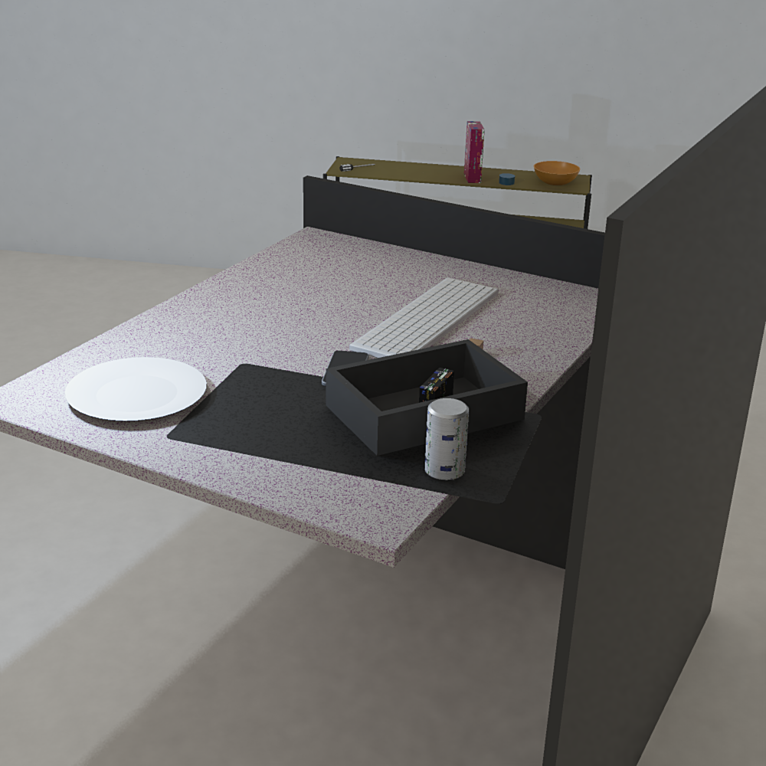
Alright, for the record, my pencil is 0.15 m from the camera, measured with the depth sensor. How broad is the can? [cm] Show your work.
Depth ≈ 186.7 cm
Edge pixels: (427, 438), (466, 440)
Span in the image = √((466 - 427)² + (440 - 438)²) = 39 px
Focal length ≈ 1160 px
Physical span = depth × span in the image / focal length = 186.7 × 39 / 1160 = 6.3 cm
